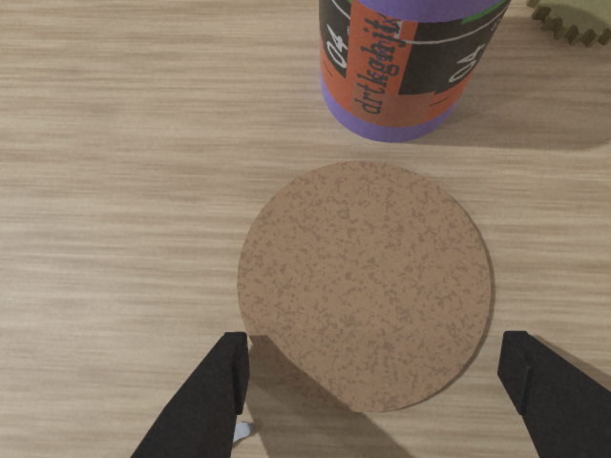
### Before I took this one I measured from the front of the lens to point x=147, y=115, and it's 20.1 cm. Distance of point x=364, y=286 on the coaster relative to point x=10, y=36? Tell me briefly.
Straight line: 18.9 cm.

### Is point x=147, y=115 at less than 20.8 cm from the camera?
Yes

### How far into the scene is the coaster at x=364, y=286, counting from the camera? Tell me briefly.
17.7 cm.

